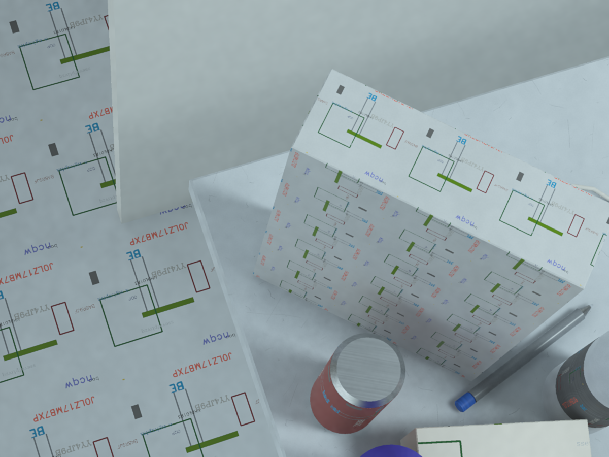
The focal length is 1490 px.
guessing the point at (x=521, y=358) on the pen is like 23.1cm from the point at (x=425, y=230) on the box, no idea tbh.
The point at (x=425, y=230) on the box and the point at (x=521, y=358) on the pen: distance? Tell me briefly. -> approx 29.9cm
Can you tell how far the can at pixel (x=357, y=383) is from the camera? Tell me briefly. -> Maybe 102.9cm.
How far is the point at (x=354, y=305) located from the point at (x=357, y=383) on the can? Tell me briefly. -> roughly 11cm
